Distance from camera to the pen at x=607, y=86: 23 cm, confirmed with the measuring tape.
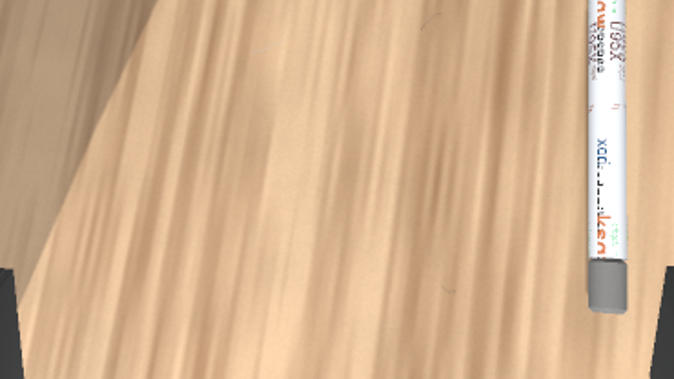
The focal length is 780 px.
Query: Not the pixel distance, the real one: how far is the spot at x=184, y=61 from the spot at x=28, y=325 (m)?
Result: 0.103 m.
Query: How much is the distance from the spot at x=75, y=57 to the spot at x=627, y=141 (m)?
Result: 0.183 m.
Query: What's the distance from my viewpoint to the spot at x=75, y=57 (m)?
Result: 0.269 m.
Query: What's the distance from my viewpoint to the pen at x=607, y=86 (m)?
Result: 0.23 m.
